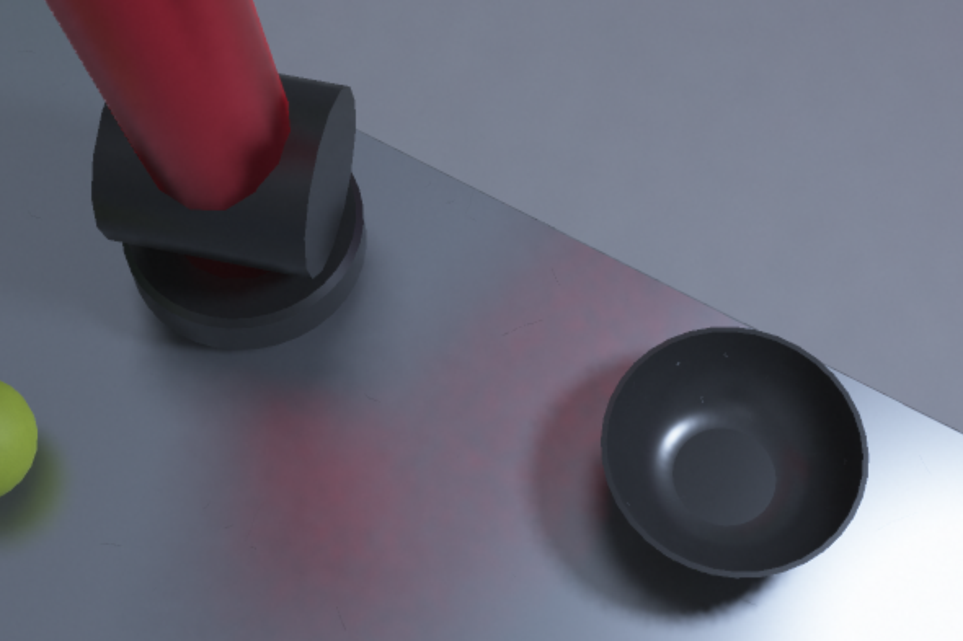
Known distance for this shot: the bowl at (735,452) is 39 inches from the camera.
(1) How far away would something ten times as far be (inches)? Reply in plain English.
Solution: Going by the figure you gave, it's 390 inches.
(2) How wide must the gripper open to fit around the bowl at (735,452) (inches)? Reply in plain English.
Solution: The width across the bowl at (735,452) works out to 5.9 inches.
